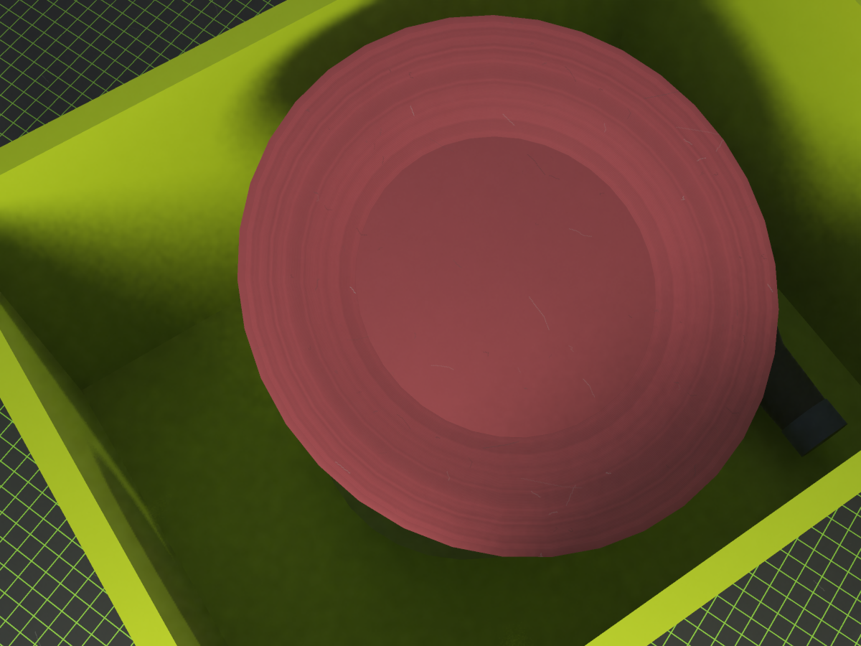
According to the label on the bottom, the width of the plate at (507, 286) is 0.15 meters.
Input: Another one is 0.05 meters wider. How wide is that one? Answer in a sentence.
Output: That comes to 0.2 meters.
